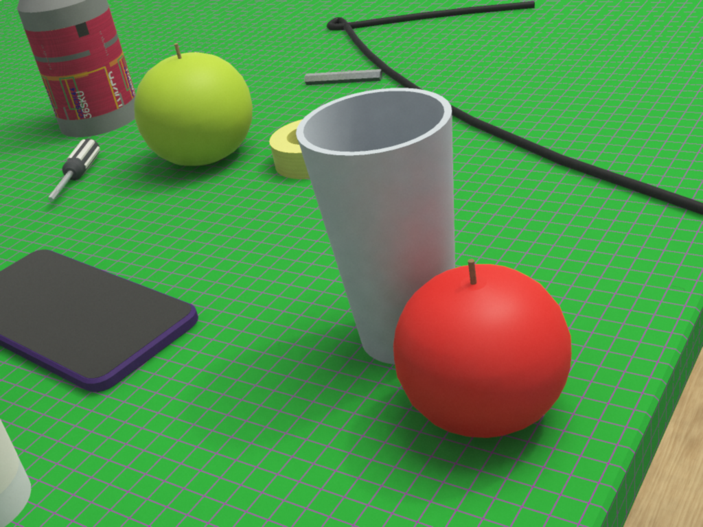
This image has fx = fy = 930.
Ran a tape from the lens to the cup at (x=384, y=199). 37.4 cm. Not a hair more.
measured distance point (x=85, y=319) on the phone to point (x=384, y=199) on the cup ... 20.1 cm
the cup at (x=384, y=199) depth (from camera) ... 37.4 cm
